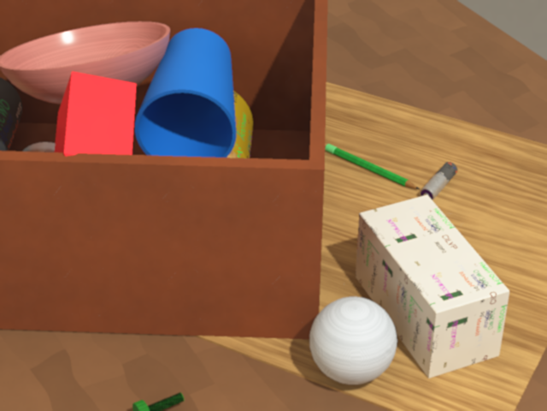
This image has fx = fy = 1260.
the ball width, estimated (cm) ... 6
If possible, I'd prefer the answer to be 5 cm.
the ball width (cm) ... 6
